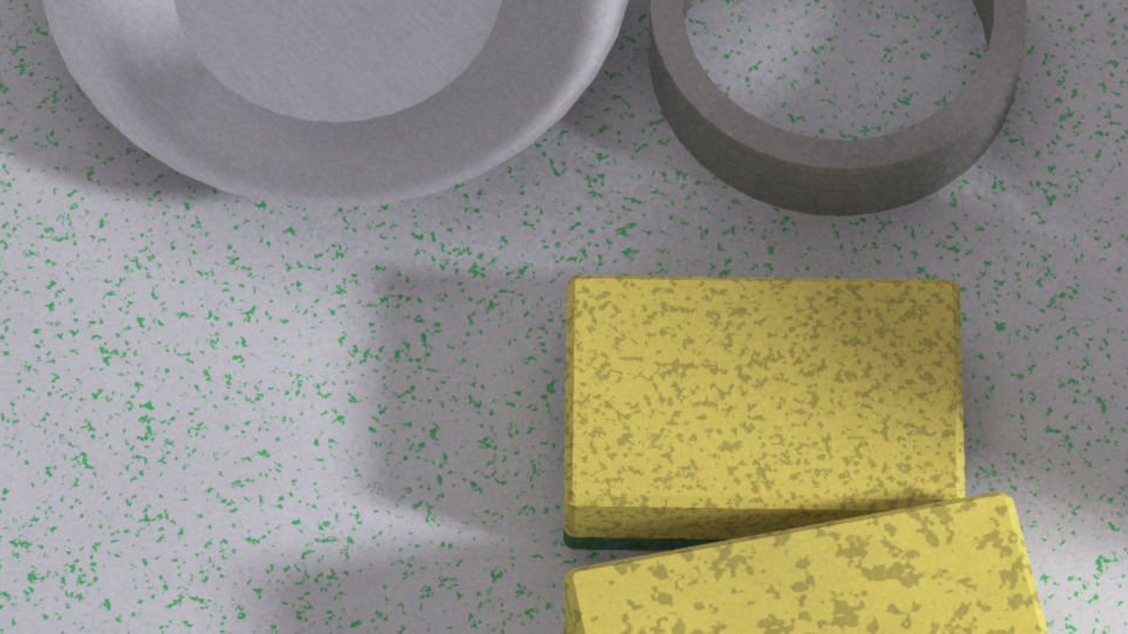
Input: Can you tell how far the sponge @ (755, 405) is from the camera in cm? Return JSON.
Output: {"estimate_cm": 132}
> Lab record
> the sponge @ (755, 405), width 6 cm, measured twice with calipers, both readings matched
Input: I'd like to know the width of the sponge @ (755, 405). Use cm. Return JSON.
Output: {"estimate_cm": 6}
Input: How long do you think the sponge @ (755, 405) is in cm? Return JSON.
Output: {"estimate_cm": 9}
